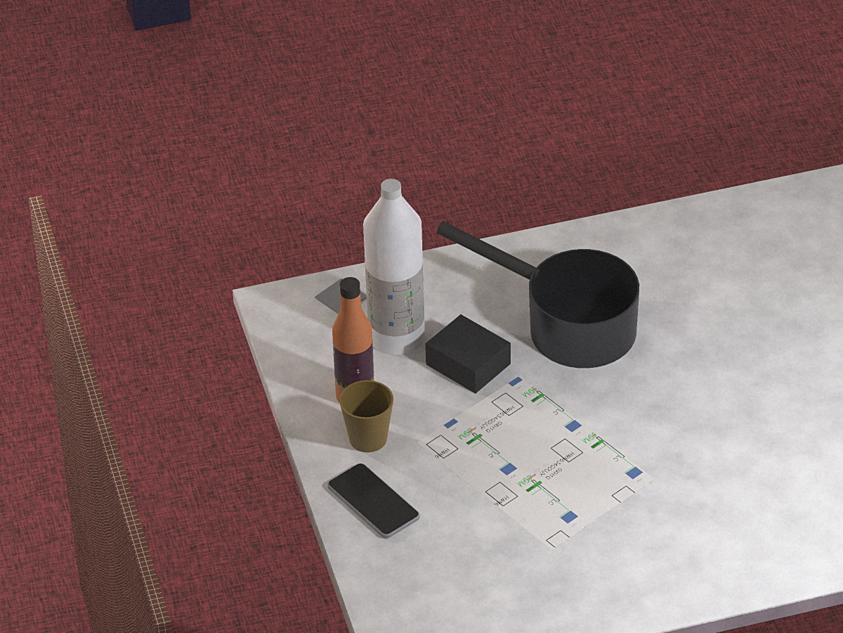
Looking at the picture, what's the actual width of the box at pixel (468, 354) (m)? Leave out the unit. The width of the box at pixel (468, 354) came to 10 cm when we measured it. 0.1
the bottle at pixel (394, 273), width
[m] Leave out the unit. 0.08
